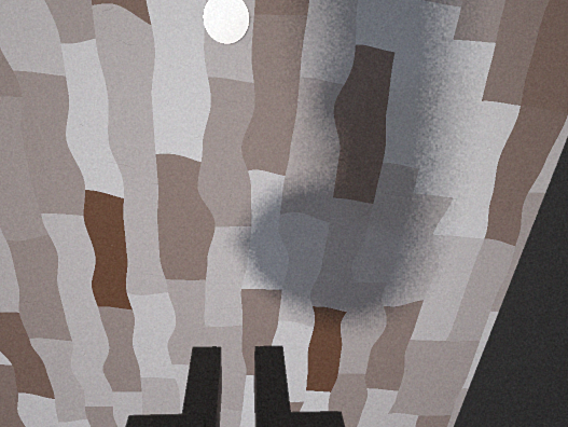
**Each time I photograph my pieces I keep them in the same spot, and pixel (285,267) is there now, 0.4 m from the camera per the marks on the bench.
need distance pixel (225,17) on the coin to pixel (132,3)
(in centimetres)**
6.9 centimetres

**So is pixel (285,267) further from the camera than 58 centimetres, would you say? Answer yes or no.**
No

